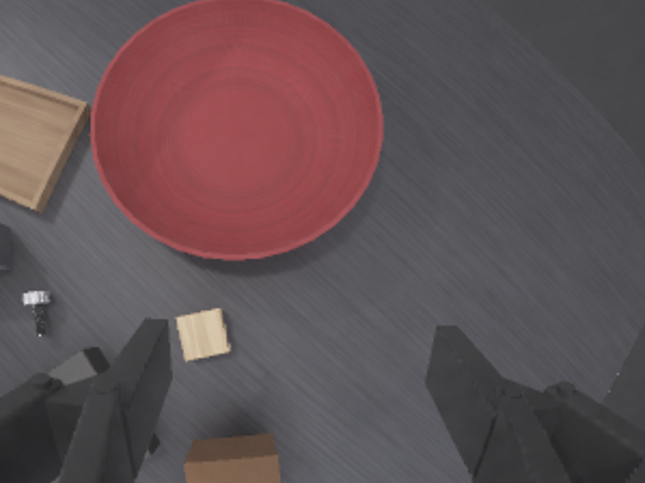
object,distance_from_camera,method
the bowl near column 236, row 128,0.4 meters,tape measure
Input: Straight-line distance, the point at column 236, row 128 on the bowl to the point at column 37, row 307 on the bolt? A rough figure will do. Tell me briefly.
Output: It comes to 0.23 meters.
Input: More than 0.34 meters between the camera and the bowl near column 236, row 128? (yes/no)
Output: yes
